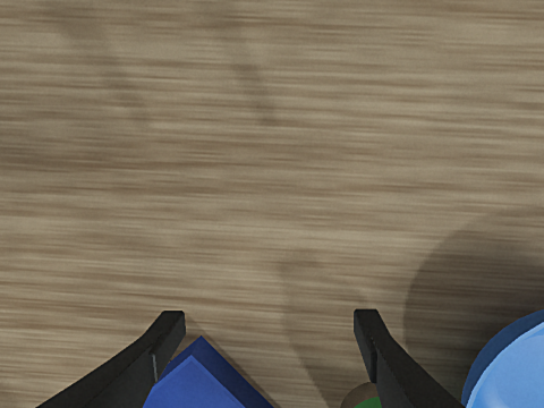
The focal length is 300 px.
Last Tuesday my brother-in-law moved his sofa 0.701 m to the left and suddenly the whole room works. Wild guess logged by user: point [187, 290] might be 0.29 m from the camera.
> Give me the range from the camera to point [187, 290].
0.227 m
